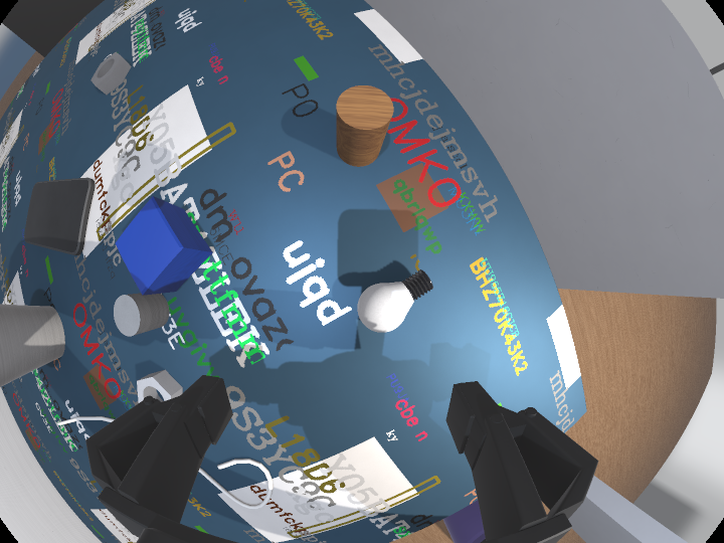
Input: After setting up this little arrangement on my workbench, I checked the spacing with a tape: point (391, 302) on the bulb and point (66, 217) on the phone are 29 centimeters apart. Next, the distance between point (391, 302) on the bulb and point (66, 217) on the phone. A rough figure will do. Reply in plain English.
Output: 29 centimeters
